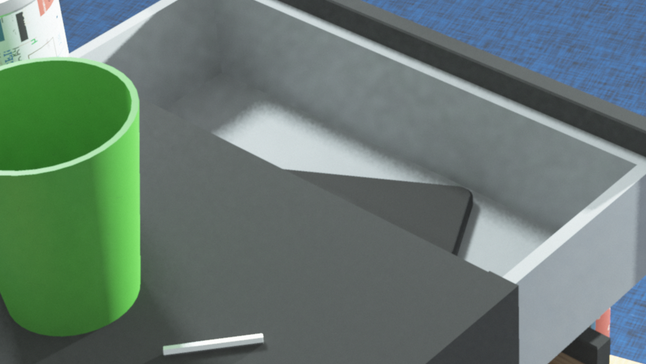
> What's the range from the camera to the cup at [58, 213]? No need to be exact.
73 centimeters.
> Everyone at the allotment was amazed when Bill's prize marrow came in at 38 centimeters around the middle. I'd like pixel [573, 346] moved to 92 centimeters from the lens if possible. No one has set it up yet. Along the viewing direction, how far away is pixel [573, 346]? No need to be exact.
94 centimeters.
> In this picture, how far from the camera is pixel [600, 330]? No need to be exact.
126 centimeters.
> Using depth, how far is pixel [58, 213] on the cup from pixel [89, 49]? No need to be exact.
32 centimeters.
